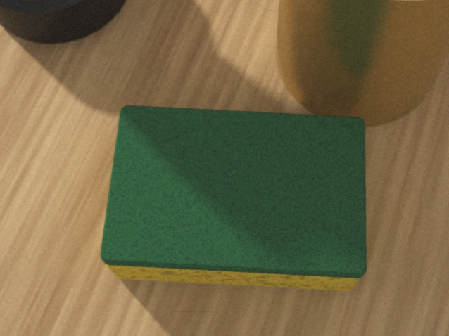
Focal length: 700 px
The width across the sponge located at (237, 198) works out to 0.07 m.
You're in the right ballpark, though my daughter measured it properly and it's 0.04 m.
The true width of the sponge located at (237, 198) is 0.04 m.
